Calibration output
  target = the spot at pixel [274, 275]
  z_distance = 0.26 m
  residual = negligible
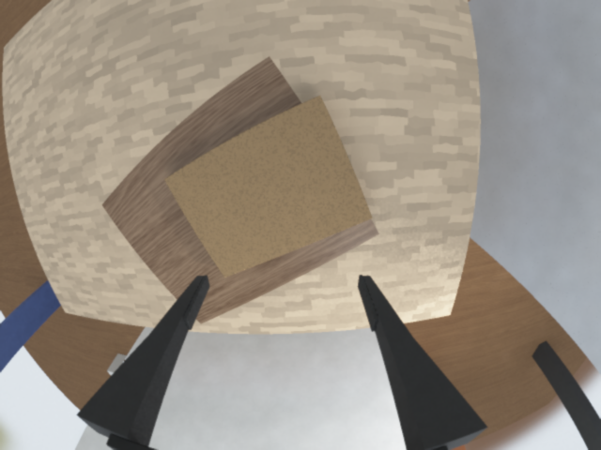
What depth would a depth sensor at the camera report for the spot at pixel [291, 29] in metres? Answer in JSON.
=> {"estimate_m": 0.171}
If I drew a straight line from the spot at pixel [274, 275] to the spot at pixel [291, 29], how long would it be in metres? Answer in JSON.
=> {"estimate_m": 0.232}
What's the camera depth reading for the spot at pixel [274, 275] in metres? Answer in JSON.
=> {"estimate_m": 0.26}
